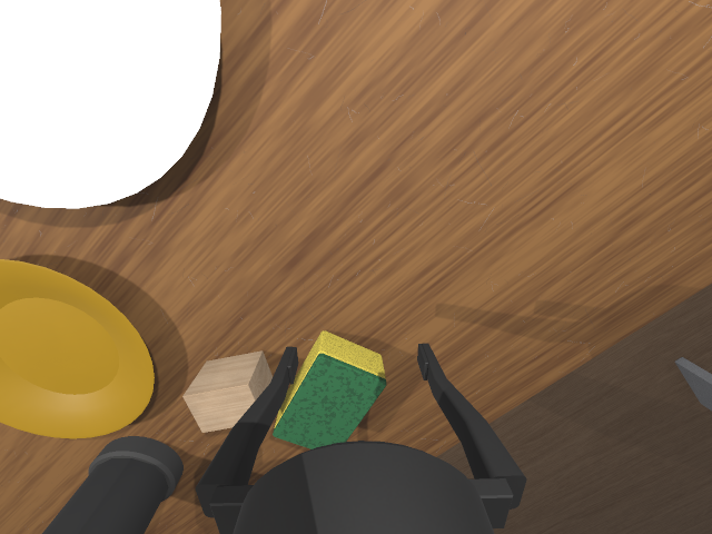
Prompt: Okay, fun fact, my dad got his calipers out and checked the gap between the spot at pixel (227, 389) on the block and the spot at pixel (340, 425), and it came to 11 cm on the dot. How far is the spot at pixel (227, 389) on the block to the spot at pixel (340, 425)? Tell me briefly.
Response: It comes to 11 cm.

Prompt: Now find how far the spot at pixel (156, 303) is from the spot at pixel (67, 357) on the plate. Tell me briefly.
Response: Straight line: 11.1 cm.

